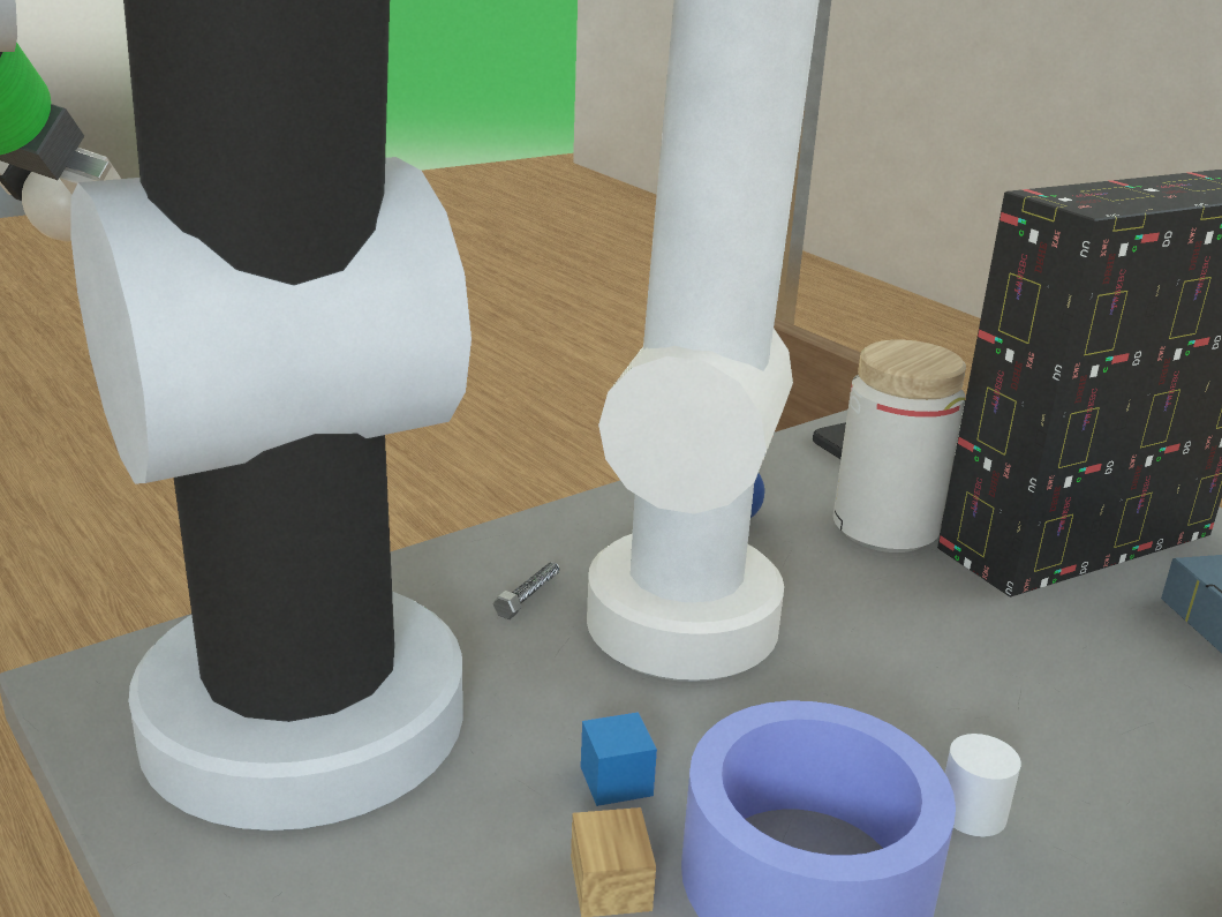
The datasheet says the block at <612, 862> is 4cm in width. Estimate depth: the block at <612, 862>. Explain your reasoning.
Real span ≈ 4.0 cm (as stated)
Edges: (571, 865), (653, 858)
Span in the image = √((653 - 571)² + (865 - 858)²) = 82 px
Focal length ≈ 1200 px
Depth = focal length · real span / span in the image = 1200 · 4.0 / 82 = 58.5 cm
